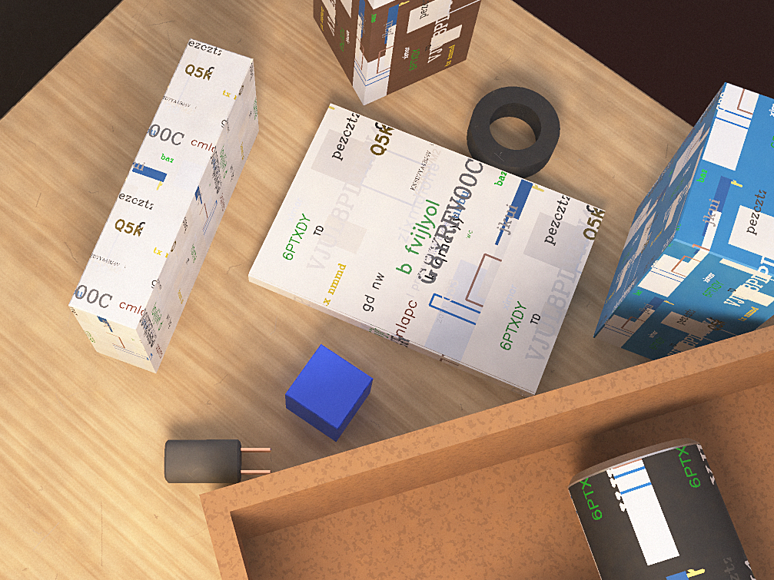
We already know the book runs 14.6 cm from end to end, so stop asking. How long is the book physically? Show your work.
Real size ≈ 14.6 cm (your figure)
Answer: 14.6 cm
